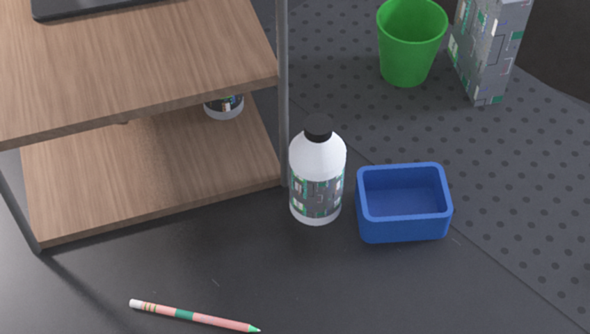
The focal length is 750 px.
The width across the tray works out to 105 millimetres.
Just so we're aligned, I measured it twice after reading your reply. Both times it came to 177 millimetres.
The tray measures 177 millimetres across.
